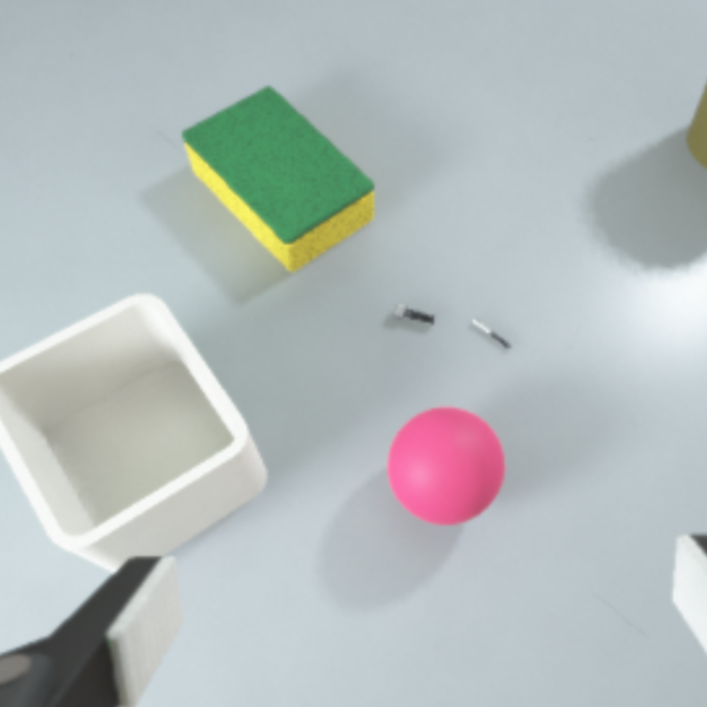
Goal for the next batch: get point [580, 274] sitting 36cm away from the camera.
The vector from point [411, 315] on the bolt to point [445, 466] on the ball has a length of 11.7cm.
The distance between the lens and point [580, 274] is 40.4cm.
